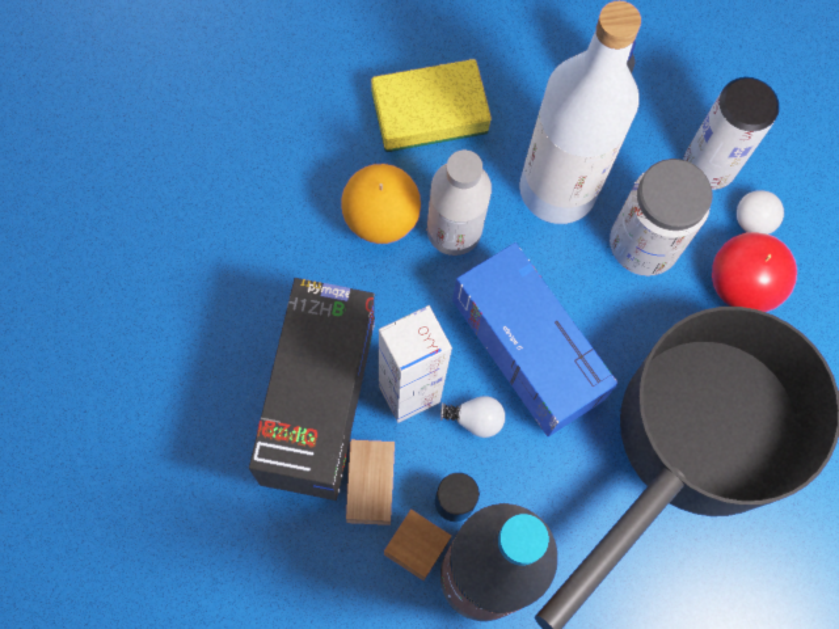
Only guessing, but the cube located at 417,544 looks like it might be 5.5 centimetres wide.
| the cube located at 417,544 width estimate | 4.1 centimetres. |
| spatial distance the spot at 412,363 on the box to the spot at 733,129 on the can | 36.8 centimetres. |
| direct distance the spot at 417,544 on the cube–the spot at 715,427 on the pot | 29.6 centimetres. |
